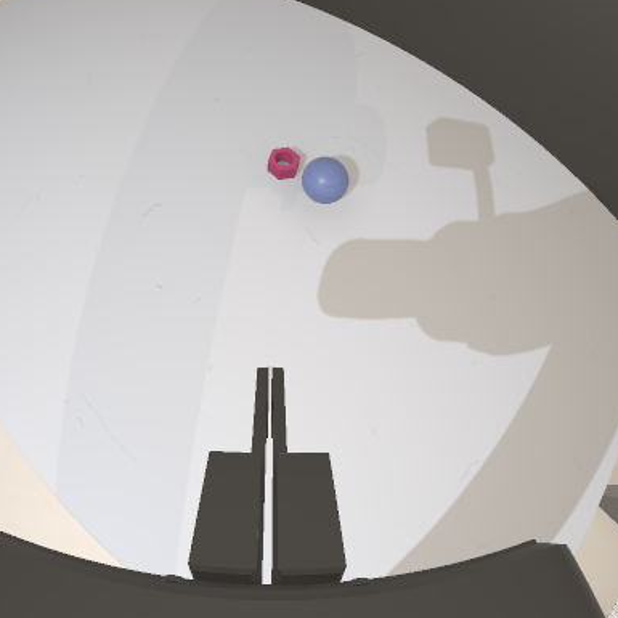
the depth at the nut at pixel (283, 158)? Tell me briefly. Maybe 0.309 meters.
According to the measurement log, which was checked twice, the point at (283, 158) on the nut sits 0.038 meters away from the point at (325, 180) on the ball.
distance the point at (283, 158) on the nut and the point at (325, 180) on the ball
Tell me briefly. According to the information above, 0.038 meters.
